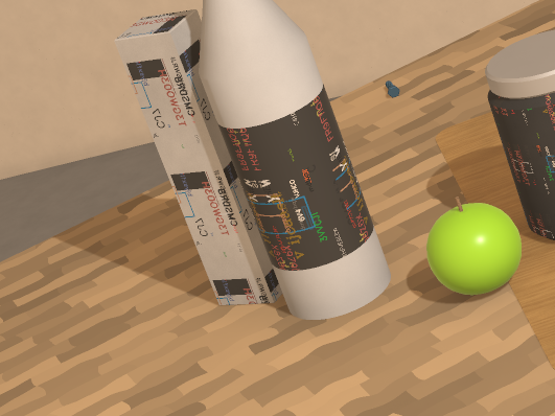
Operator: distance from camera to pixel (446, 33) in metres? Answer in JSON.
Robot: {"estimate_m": 4.1}
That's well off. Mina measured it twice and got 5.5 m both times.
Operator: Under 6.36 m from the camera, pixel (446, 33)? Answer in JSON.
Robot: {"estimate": true}
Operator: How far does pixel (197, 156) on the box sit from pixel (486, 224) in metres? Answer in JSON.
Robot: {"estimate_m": 0.29}
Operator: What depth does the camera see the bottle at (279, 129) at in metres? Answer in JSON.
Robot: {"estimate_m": 1.65}
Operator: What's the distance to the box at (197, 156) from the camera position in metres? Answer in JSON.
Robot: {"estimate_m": 1.74}
